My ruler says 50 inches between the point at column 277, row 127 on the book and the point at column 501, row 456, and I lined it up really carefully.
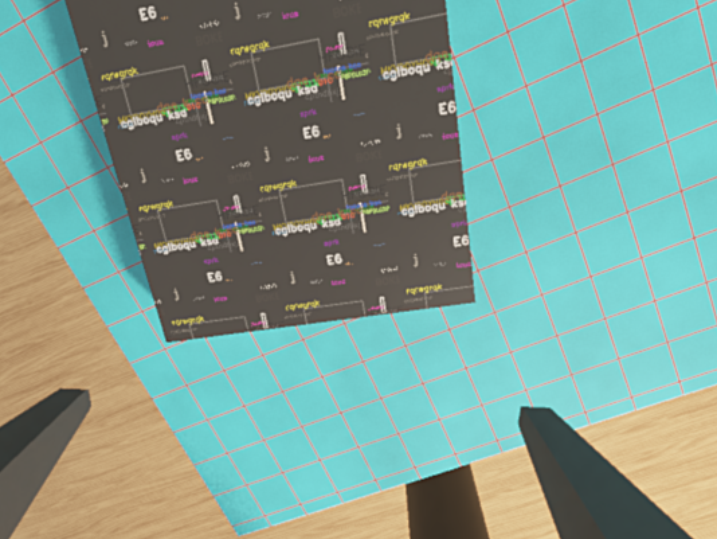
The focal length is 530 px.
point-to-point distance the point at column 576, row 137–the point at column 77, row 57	10 inches.
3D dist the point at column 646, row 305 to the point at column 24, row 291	52 inches.
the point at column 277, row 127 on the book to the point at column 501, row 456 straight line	50 inches.
